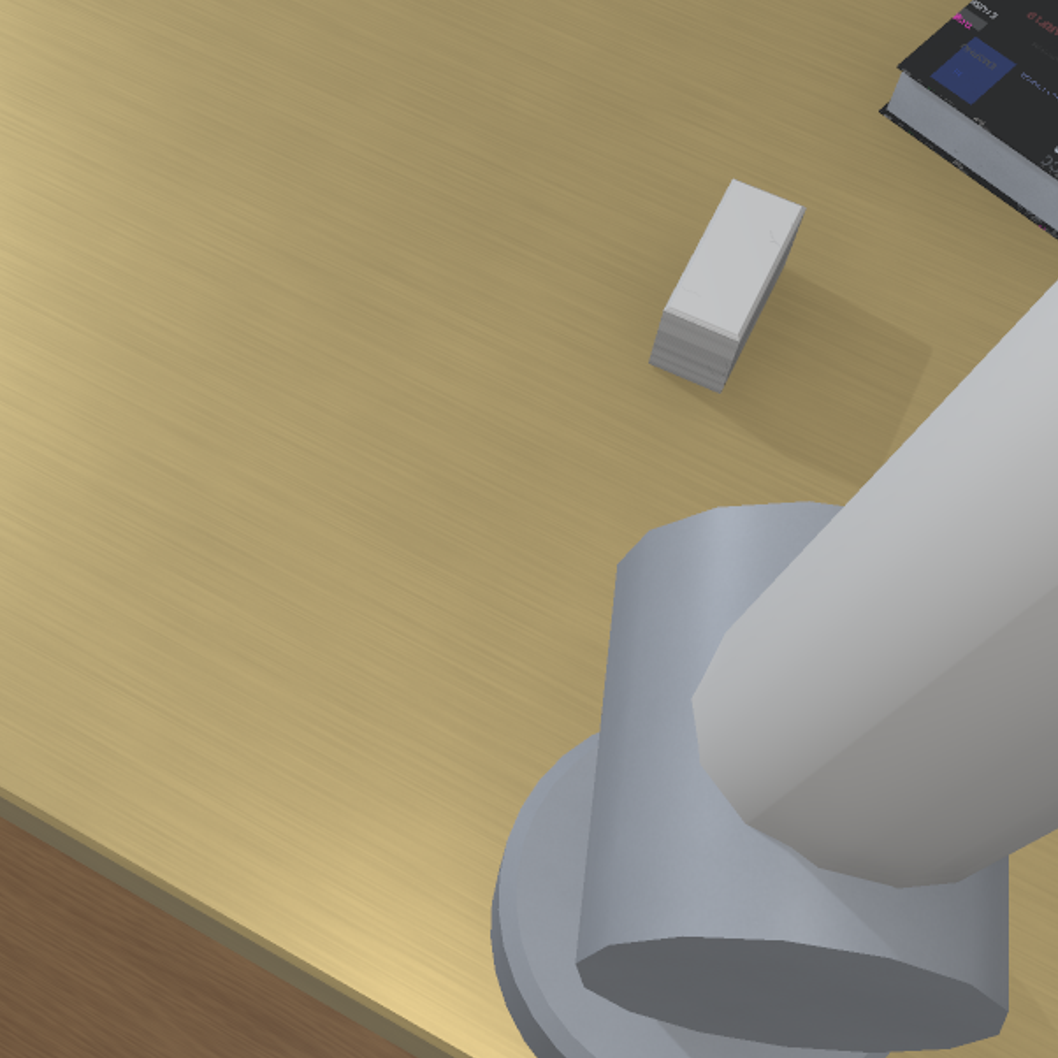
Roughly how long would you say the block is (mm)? 60 millimetres
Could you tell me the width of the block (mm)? 24 millimetres
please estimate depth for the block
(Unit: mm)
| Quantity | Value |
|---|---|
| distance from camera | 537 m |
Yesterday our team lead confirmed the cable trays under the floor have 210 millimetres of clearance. That 537 m doesn't fit this picture. I'd estimate 537 millimetres.
